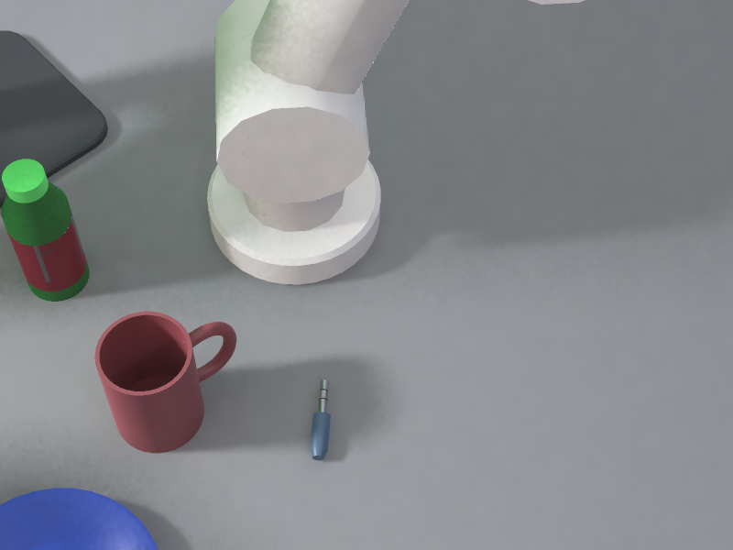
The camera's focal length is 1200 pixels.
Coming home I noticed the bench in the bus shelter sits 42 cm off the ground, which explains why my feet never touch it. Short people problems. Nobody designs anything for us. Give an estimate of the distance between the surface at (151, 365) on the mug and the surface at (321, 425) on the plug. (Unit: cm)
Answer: The vector from the surface at (151, 365) on the mug to the surface at (321, 425) on the plug has a length of 13.6 centimeters.
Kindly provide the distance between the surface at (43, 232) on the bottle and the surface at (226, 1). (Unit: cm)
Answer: Taking depth into account, the surface at (43, 232) on the bottle and the surface at (226, 1) are 36.2 centimeters apart.
